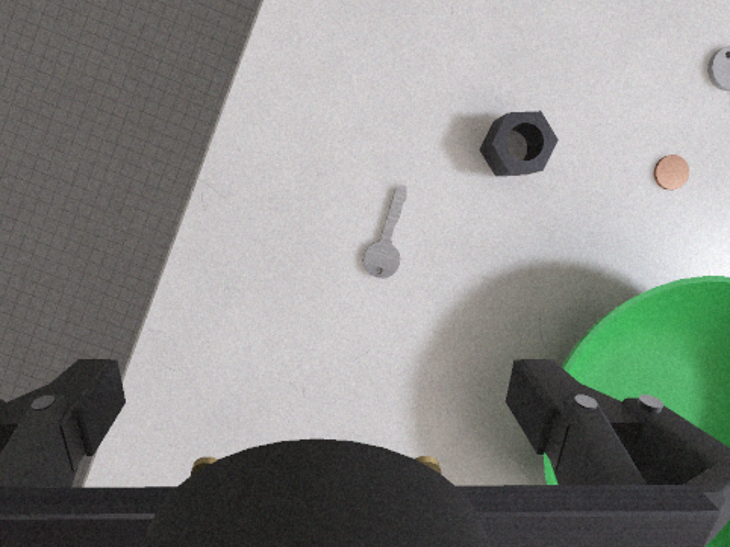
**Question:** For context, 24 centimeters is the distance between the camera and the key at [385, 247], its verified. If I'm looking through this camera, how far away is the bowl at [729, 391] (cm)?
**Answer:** 27.6 centimeters from the camera.

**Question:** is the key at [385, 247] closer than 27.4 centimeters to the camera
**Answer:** Yes

